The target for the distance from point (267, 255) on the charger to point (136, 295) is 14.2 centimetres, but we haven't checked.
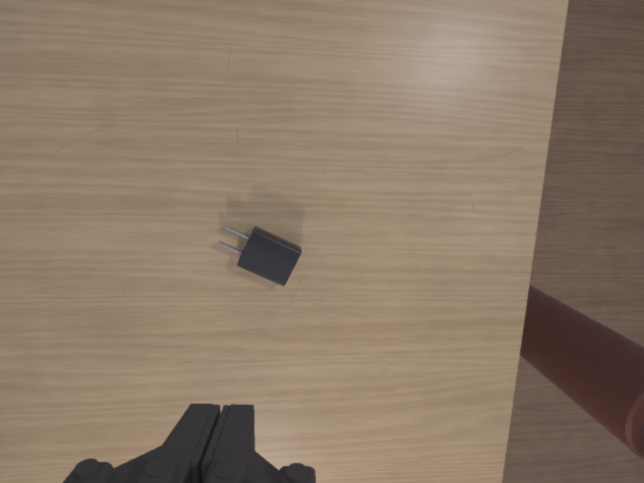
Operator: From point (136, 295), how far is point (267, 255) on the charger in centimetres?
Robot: 10.6 centimetres
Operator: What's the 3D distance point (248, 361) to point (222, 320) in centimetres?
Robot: 4.1 centimetres
